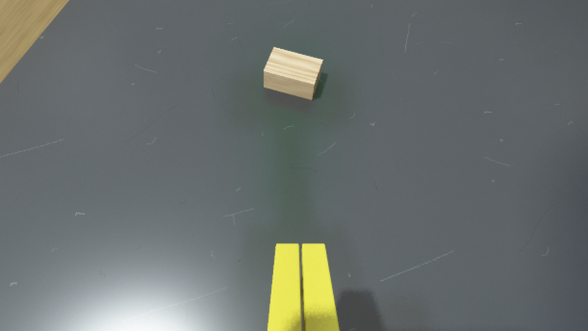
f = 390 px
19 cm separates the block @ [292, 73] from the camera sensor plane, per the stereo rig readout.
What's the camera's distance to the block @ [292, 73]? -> 19 cm
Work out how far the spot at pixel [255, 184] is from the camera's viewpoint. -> 17.5 cm
